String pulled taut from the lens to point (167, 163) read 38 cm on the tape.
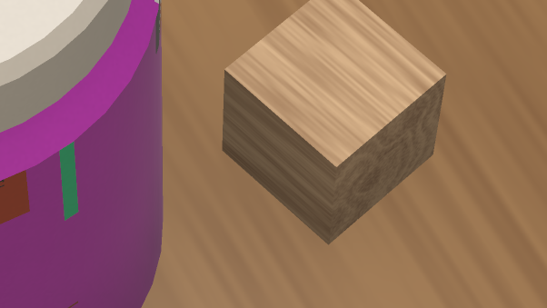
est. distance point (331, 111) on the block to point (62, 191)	6 cm.
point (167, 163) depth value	38 cm.
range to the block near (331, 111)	36 cm.
